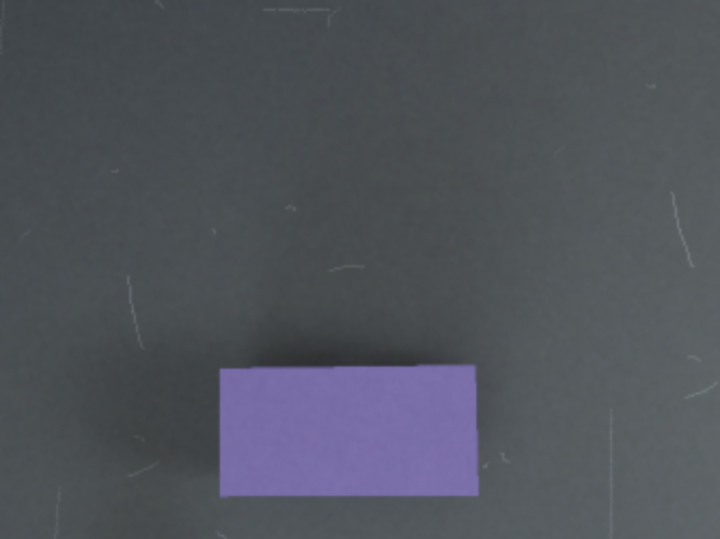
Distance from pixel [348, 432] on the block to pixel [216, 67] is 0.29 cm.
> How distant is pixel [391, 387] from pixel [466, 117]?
My estimate is 10.5 cm.
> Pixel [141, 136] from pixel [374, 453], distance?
Estimated: 14.6 cm.
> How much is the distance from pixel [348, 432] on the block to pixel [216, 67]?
It looks closer to 14.4 cm, so I'd double-check that 0.29 cm.
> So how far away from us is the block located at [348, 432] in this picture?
Close to 23.8 cm.
